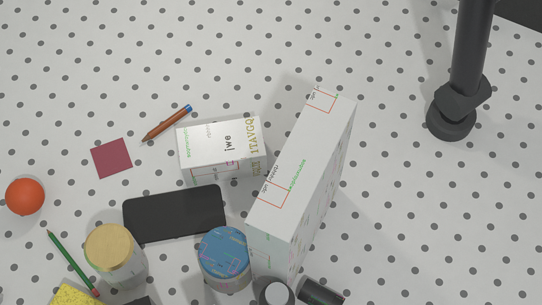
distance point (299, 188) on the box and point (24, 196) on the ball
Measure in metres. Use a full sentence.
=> Measured in 3D, the distance from point (299, 188) on the box to point (24, 196) on the ball is 0.461 m.
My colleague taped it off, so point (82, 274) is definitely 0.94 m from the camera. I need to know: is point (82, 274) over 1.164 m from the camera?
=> no
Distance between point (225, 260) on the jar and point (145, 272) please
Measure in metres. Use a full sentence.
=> Measured point to point, point (225, 260) on the jar and point (145, 272) are 0.136 m apart.
